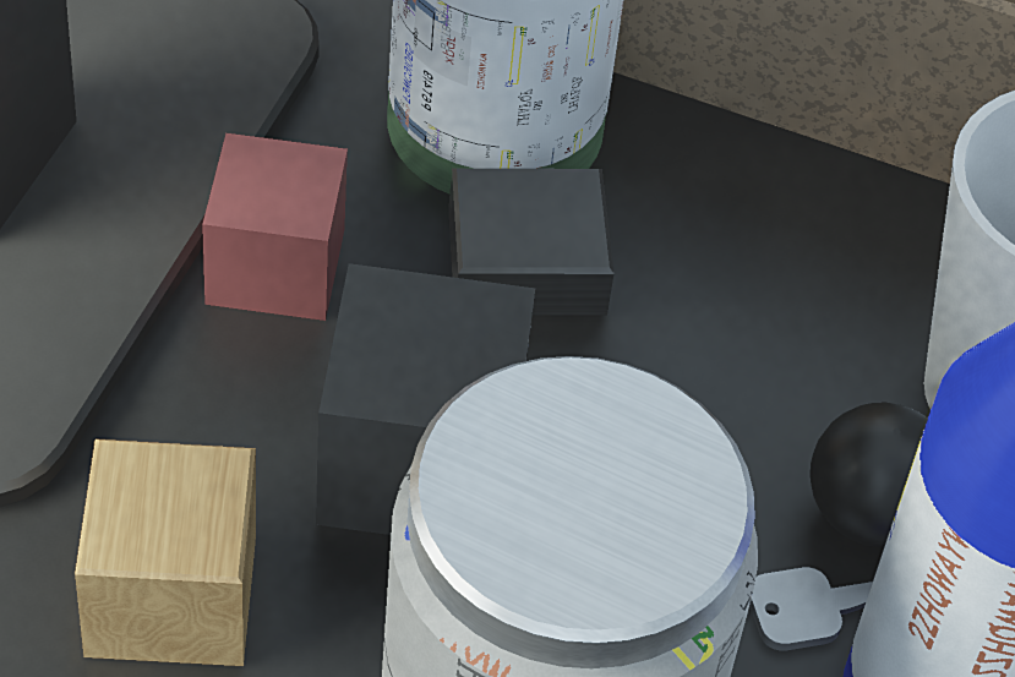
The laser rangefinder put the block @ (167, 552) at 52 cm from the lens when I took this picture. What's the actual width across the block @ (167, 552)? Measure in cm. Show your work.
Depth ~ 52.0 cm (given)
Edge pixels: (80, 547), (252, 557)
Size in pixels = sqrt((252 - 80)**2 + (557 - 547)**2) = 172 px
Focal length ~ 2500 px
Real size = depth * size in pixels / focal length = 52.0 * 172 / 2500 = 3.6 cm
